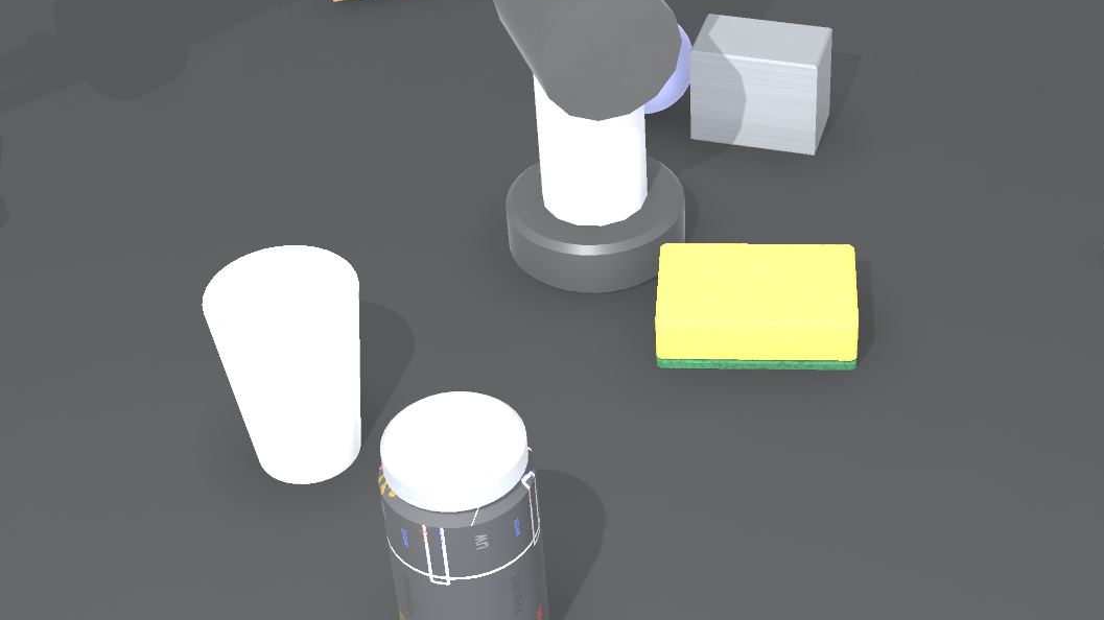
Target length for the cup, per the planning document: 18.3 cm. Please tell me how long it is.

12.1 cm

